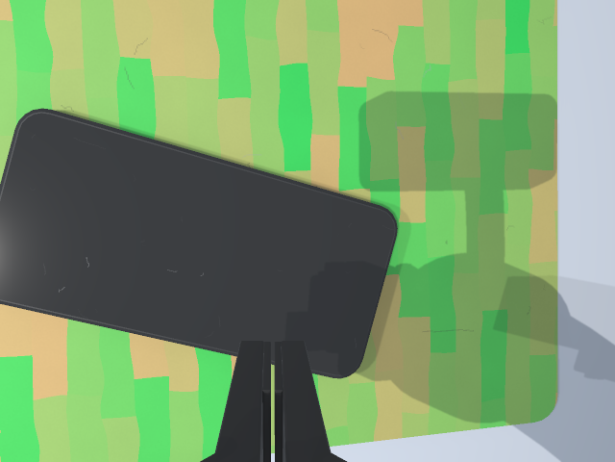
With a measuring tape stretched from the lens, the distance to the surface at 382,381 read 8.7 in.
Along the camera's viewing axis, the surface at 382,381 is 8.7 in out.
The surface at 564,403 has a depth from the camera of 9.6 in.
